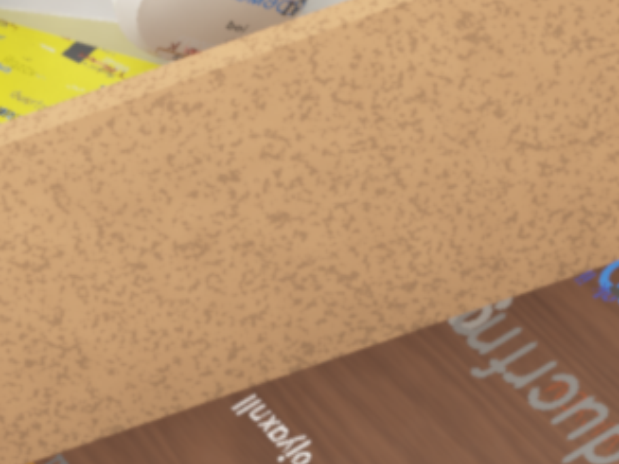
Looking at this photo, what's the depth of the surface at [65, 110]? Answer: 1.37 meters
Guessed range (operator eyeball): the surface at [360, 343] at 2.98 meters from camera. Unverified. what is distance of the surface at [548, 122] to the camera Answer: 1.38 meters
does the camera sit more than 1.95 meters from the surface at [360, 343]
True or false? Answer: False
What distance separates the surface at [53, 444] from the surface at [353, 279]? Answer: 0.11 meters
